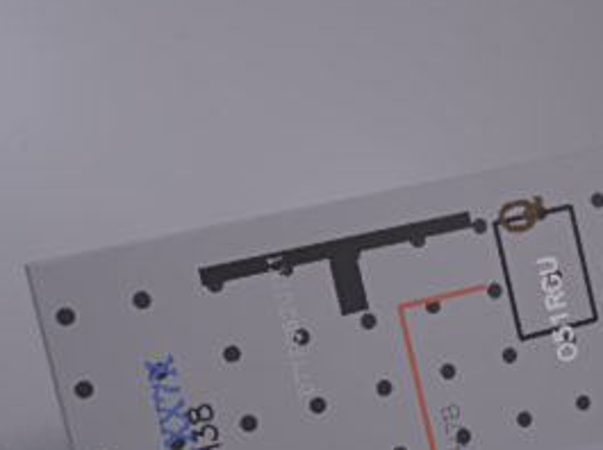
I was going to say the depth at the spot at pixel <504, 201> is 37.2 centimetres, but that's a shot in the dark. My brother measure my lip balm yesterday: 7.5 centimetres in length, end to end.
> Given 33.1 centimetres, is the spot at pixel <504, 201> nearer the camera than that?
yes
